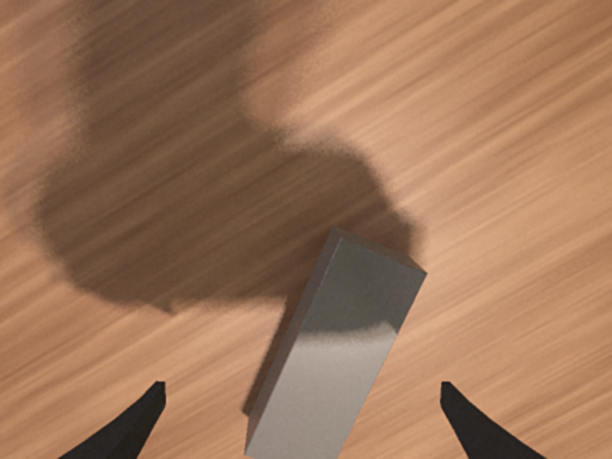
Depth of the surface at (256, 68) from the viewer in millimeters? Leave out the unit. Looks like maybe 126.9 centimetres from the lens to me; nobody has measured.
185
